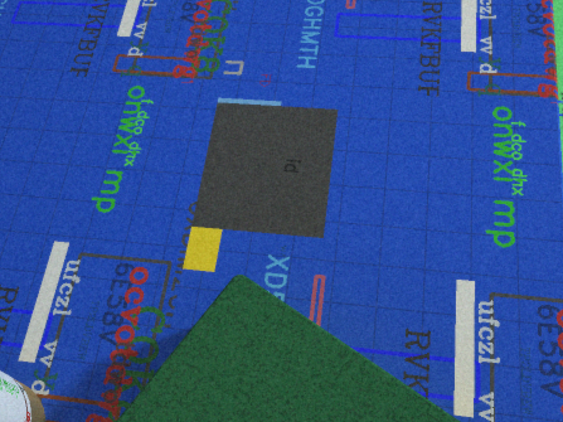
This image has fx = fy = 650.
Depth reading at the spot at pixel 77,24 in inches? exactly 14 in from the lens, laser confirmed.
14 in

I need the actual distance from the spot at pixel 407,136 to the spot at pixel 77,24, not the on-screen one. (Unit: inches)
7.4 in

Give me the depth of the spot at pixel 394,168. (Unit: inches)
11.8 in

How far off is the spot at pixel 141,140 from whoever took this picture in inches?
12.5 in

